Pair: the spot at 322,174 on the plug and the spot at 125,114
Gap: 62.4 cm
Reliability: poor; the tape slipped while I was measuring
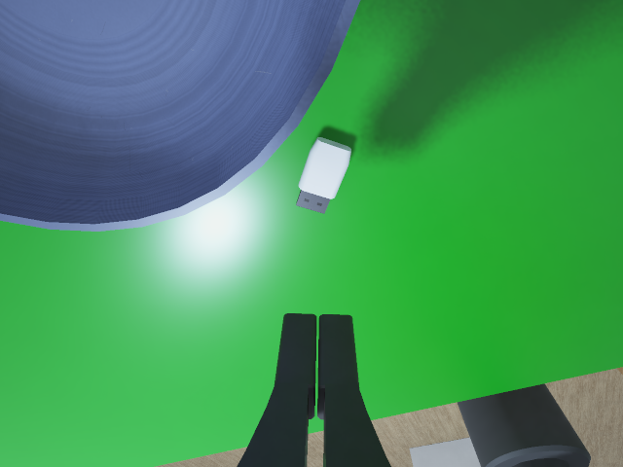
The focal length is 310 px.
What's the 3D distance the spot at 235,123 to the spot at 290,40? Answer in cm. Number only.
3
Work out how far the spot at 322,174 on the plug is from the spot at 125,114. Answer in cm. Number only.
7.9
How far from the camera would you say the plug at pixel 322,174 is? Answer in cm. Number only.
13.2
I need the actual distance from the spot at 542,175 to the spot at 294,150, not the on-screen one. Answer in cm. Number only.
11.2
